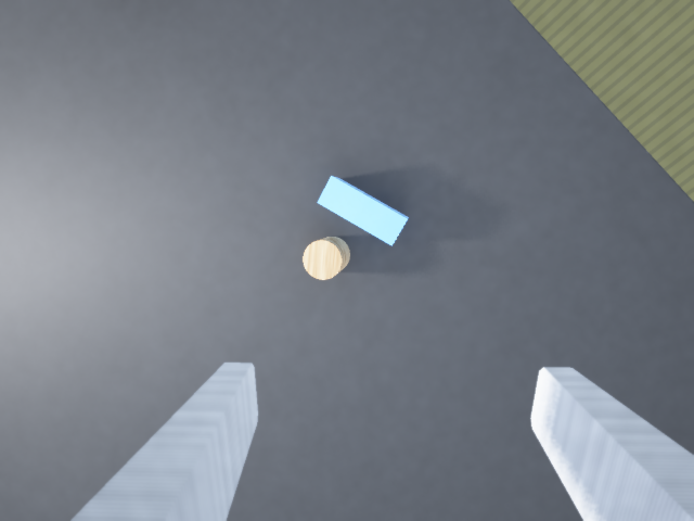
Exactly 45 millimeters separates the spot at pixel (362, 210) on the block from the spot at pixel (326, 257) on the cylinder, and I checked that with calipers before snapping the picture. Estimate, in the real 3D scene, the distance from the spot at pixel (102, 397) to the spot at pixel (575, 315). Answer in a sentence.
The vector from the spot at pixel (102, 397) to the spot at pixel (575, 315) has a length of 455 millimeters.
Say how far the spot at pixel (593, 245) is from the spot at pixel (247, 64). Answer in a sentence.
Going straight from the spot at pixel (593, 245) to the spot at pixel (247, 64) covers 307 millimeters.
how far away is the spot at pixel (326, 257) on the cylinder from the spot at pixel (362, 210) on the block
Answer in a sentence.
The vector from the spot at pixel (362, 210) on the block to the spot at pixel (326, 257) on the cylinder has a length of 45 millimeters.
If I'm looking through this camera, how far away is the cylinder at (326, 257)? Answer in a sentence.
The camera is separated from the cylinder at (326, 257) by 280 millimeters.
